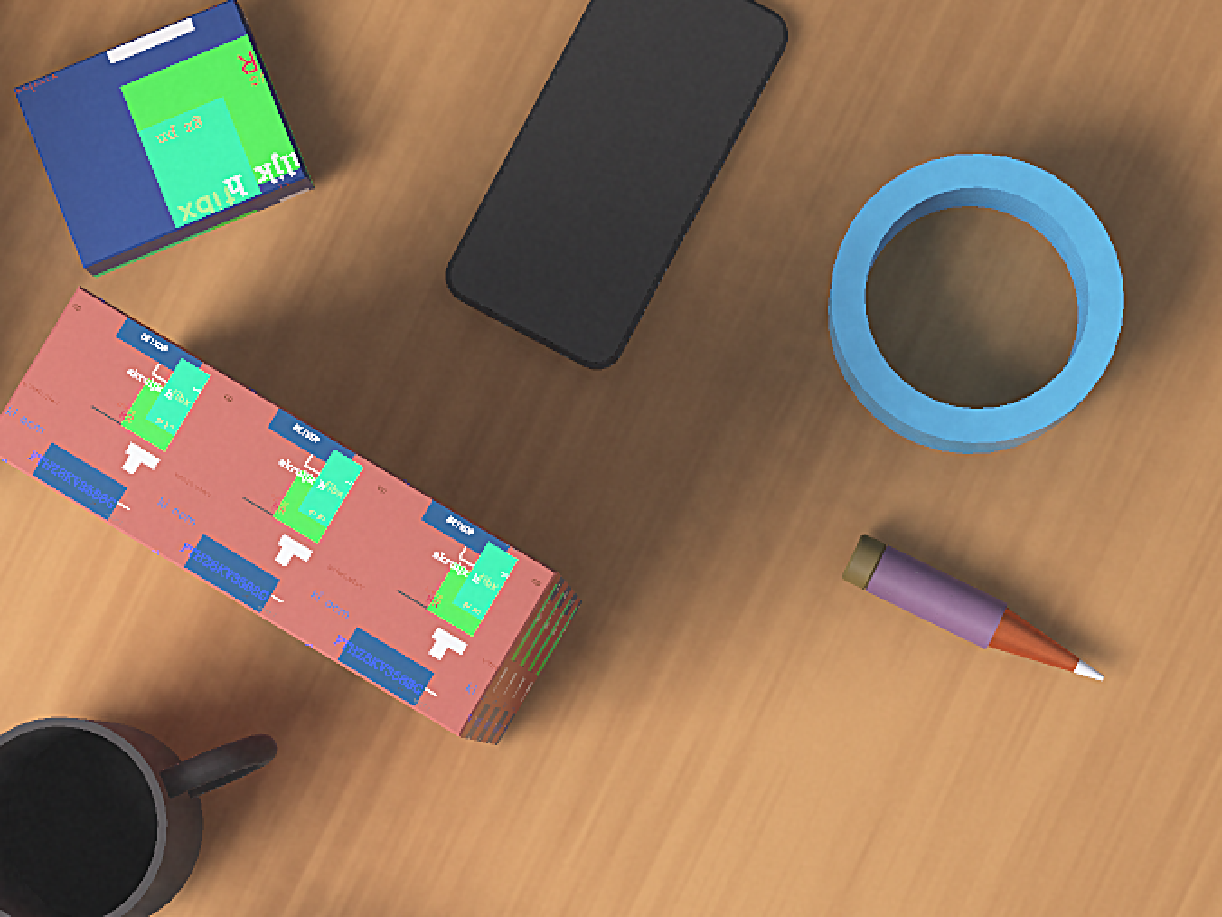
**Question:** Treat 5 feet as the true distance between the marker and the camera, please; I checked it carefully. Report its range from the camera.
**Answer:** 5 feet

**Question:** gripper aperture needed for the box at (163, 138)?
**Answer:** approx. 0.3 feet

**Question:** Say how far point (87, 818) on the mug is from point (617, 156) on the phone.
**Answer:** approx. 1 foot

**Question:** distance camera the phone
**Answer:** approx. 5.1 feet

